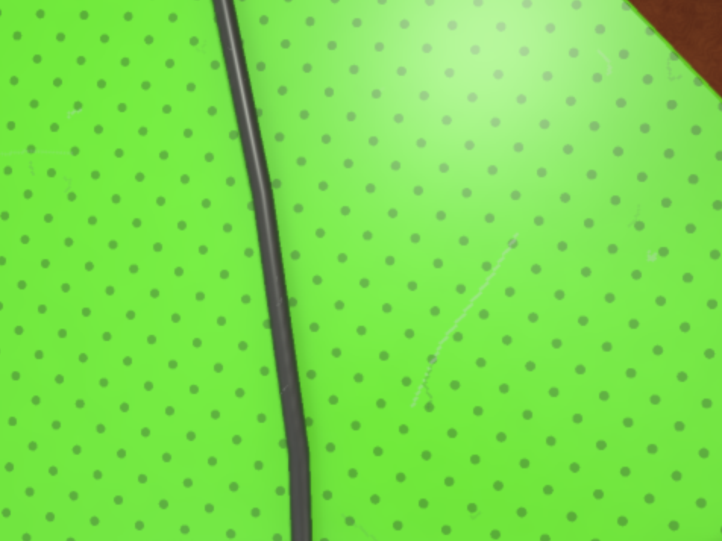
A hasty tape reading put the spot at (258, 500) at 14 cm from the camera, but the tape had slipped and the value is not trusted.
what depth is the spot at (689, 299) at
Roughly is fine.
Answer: about 16 cm
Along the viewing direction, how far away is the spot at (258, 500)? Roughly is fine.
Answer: about 16 cm
